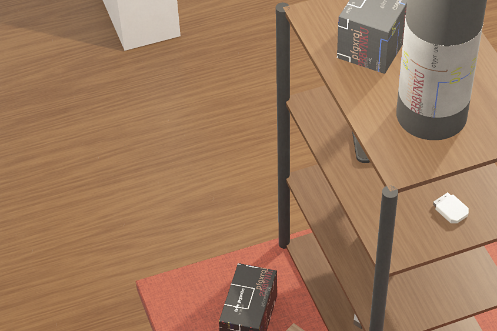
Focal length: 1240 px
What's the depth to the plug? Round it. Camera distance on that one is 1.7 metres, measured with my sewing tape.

1.7 metres.

